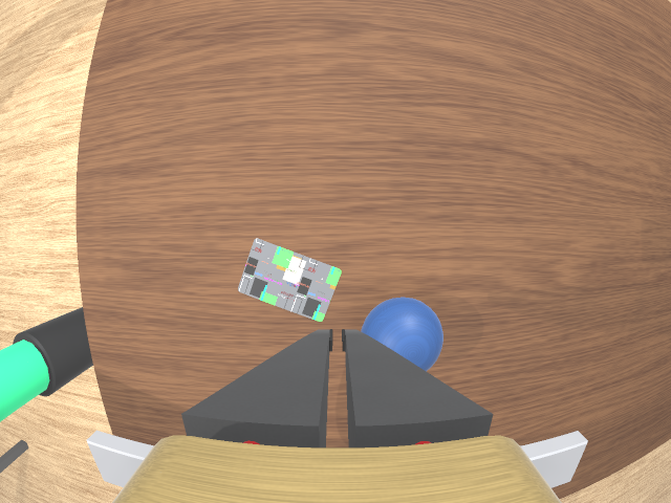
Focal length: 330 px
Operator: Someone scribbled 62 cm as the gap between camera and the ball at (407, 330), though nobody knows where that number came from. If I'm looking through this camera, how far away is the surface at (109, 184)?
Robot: 28.6 cm
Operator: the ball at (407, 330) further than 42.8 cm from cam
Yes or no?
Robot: No
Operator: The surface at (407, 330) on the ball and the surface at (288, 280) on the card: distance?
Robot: 11.9 cm
